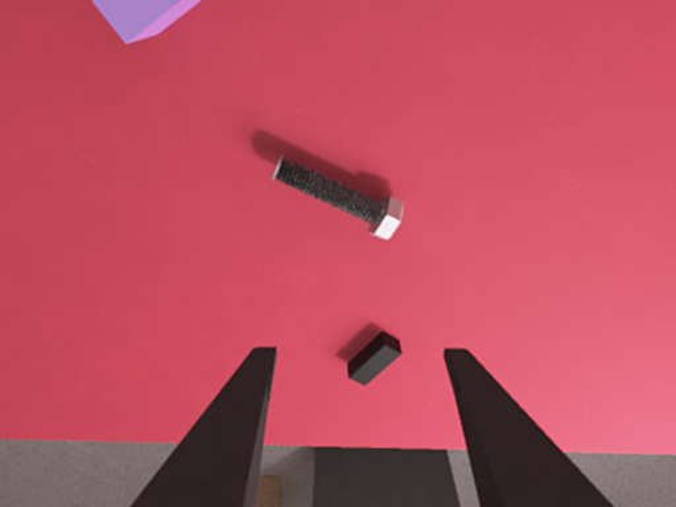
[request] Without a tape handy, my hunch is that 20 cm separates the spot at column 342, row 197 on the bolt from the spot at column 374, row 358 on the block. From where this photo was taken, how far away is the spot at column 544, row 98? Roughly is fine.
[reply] Approx. 23 cm
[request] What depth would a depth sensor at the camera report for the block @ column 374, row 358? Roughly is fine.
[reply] Approx. 32 cm
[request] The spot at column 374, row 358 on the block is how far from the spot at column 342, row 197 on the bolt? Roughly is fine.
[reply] Approx. 14 cm
